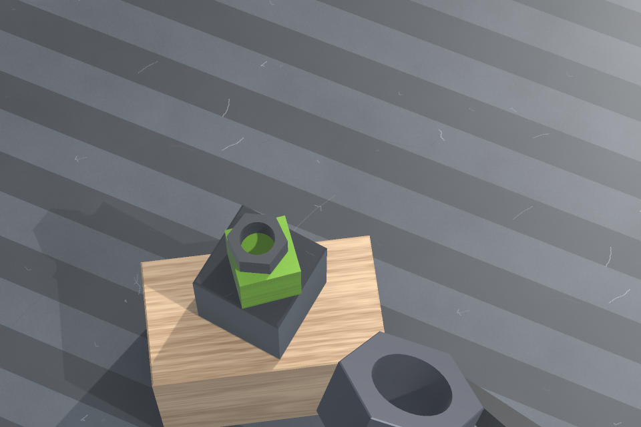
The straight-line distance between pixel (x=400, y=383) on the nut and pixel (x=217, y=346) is 10.2 in.
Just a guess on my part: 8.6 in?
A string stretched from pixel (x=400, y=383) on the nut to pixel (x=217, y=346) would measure 10.2 in.
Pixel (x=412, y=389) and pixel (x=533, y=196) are 14.3 in apart.
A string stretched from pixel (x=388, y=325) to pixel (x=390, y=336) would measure 13 in.
